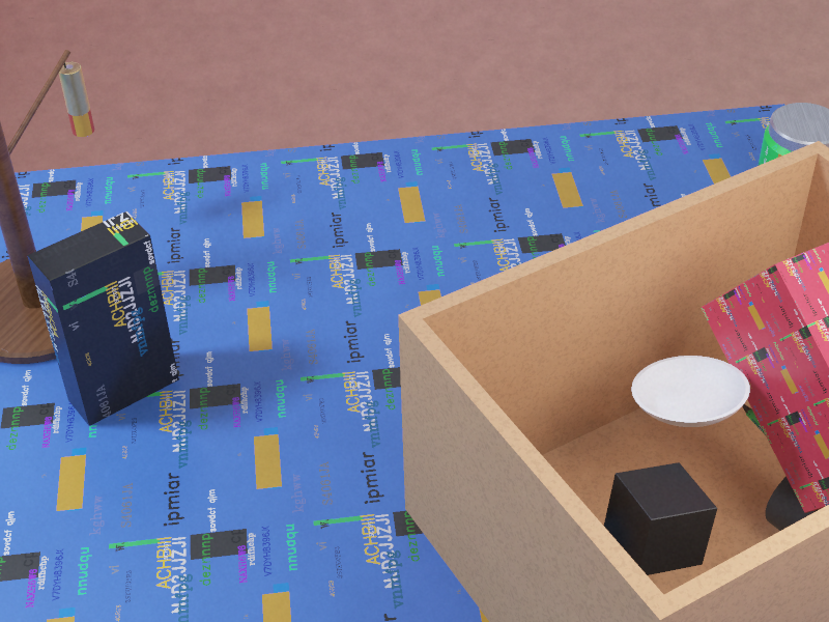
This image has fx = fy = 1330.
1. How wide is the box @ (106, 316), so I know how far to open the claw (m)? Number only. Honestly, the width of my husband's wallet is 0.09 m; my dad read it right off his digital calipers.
0.098
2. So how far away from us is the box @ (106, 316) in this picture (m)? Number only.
1.12
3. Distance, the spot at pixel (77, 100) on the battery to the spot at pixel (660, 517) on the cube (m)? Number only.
0.669
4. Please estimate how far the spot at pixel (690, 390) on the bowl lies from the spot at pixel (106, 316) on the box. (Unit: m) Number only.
0.483
